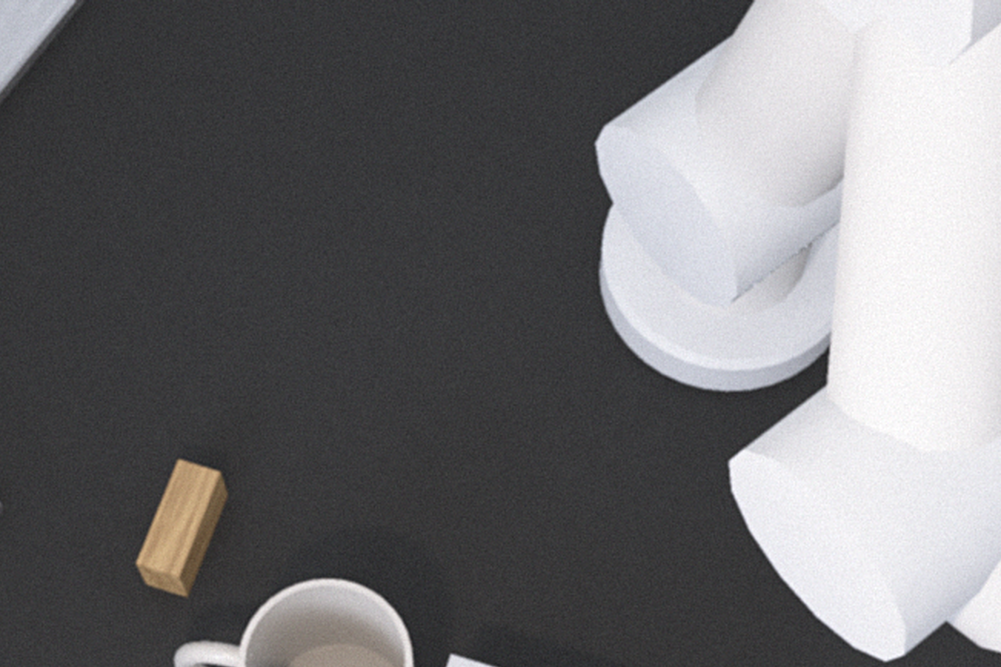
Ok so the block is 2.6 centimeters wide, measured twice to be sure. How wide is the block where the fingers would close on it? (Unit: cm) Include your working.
True size = 2.6 cm (given)
So the width is 2.6 cm.
